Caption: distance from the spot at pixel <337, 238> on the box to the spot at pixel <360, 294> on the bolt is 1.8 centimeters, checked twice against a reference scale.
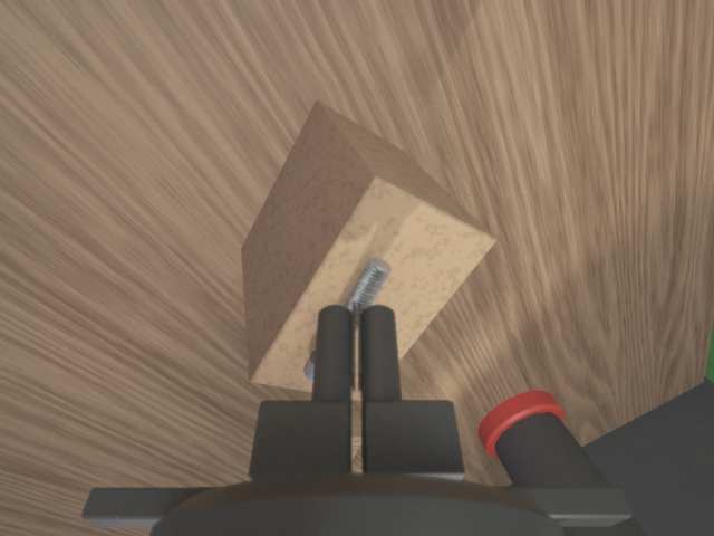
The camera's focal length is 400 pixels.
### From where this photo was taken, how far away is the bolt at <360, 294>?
About 11.9 centimeters.

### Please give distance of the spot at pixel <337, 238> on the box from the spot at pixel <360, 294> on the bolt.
1.8 centimeters.

